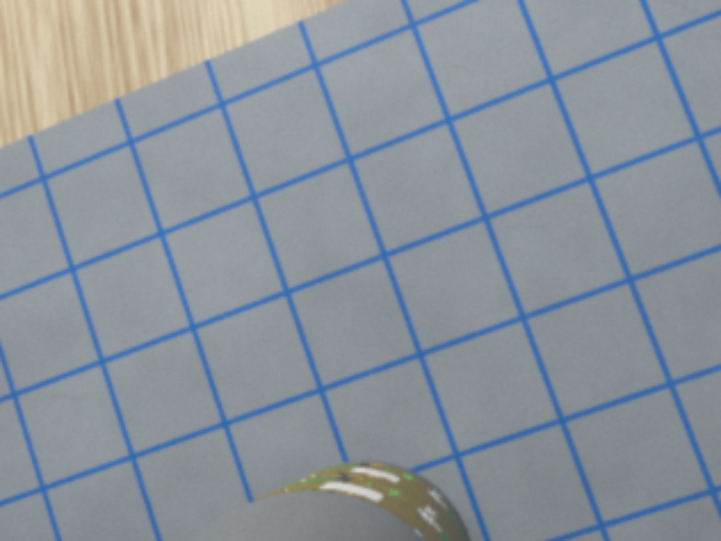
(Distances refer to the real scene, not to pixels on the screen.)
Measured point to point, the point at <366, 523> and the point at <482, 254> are 14.9 centimeters apart.
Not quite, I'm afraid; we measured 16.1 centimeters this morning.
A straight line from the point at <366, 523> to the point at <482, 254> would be 16.1 centimeters long.
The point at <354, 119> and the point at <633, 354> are 12.4 centimeters apart.
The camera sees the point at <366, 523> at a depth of 19.4 centimeters.
